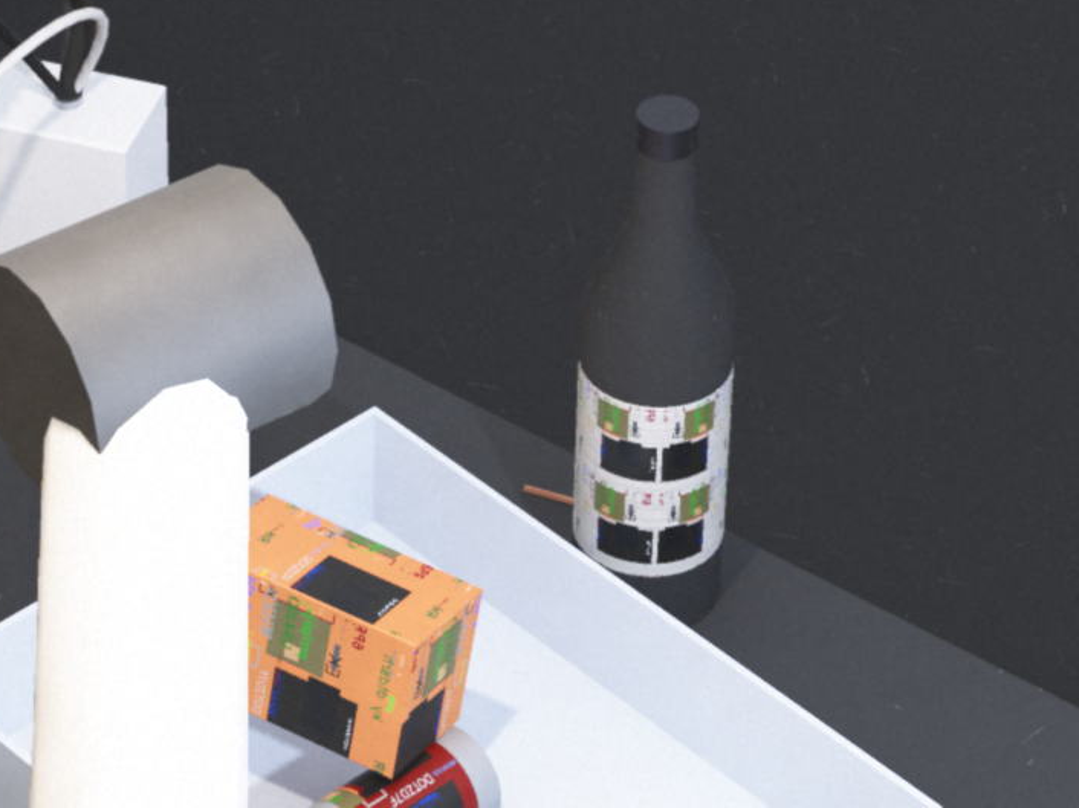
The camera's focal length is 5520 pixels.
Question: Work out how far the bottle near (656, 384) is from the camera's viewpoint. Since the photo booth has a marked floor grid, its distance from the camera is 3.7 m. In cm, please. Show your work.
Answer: Distance = 370.0 cm (as stated)
So the depth is 370.0 cm.
